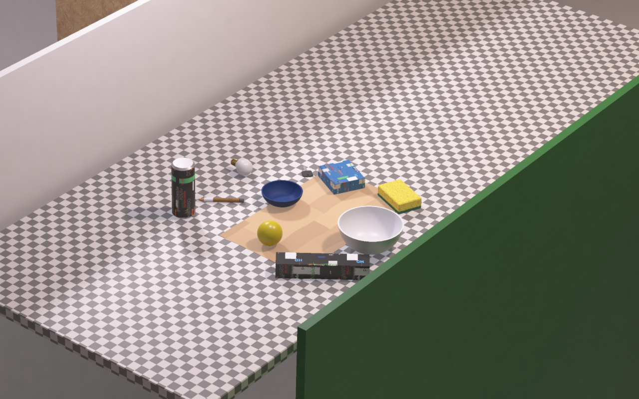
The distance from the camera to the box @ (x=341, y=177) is 4.66 metres.
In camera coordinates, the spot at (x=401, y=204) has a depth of 4.57 metres.
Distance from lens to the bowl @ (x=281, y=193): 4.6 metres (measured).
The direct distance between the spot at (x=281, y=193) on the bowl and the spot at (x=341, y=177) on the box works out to 0.14 metres.
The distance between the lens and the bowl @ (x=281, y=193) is 4.6 metres.
